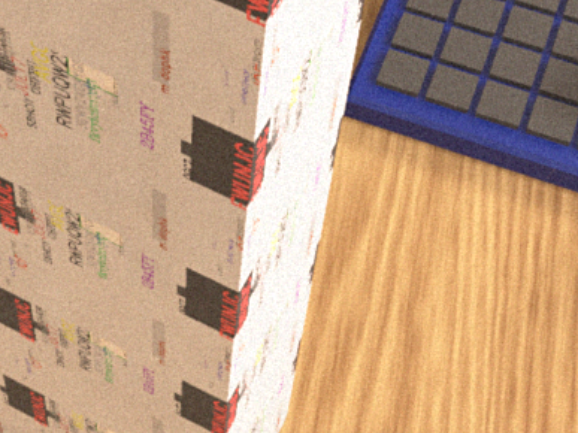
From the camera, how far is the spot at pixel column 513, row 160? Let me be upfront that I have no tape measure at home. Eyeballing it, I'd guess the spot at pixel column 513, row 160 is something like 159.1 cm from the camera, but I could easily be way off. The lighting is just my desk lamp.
55.3 cm
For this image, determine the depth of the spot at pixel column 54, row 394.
43 cm
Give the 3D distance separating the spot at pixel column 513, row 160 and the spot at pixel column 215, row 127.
29.3 cm
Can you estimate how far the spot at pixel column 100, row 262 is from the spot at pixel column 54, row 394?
9.7 cm
